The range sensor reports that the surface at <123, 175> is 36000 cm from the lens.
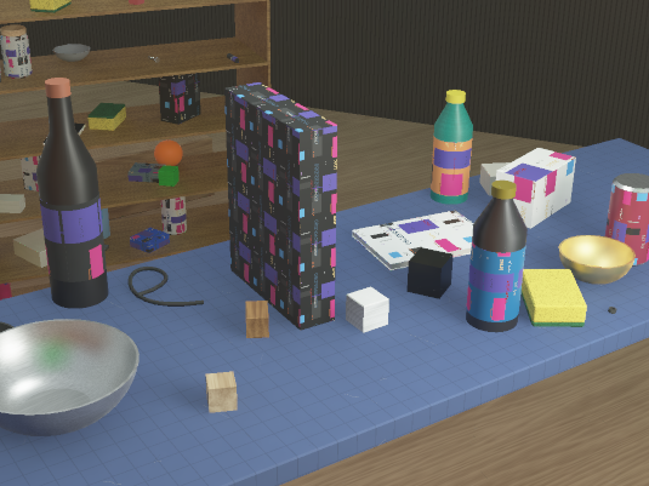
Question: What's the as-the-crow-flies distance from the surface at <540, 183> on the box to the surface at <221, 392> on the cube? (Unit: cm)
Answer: 67.7 cm

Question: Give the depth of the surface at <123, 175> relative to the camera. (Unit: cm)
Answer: I think there's been a mix-up: it looks like 295.9 cm, not 36000 cm.

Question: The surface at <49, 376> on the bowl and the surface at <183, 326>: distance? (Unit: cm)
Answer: 19.6 cm

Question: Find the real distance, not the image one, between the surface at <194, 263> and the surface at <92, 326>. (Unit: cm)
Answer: 30 cm

